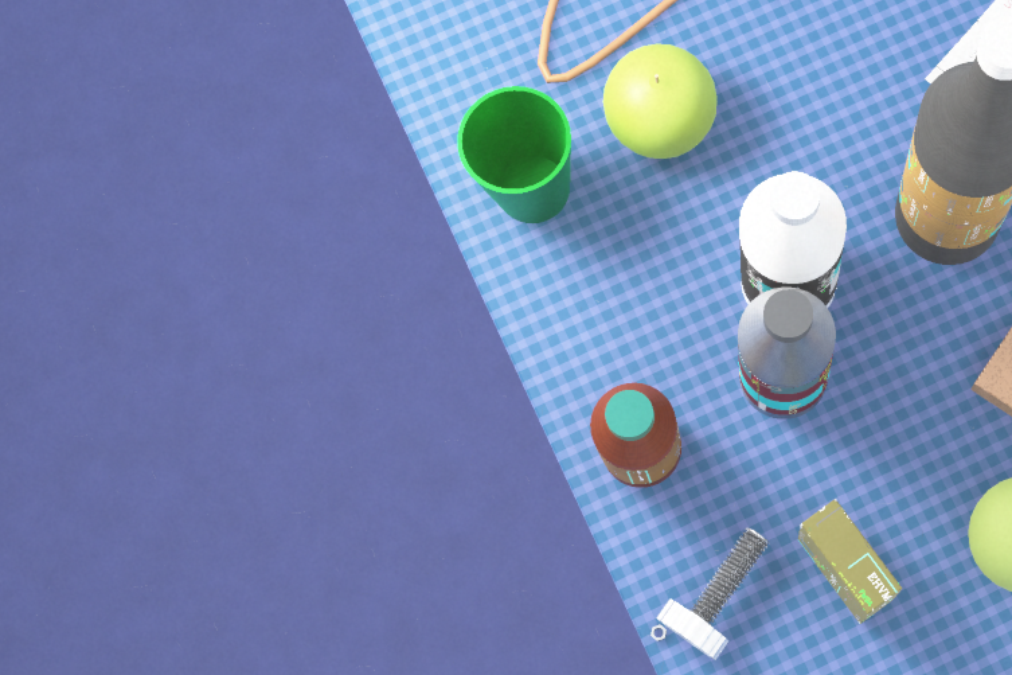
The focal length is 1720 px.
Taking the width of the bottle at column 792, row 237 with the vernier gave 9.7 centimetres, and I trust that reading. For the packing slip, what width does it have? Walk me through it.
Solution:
True size = 9.7 cm (given)
Answer: 9.7 cm
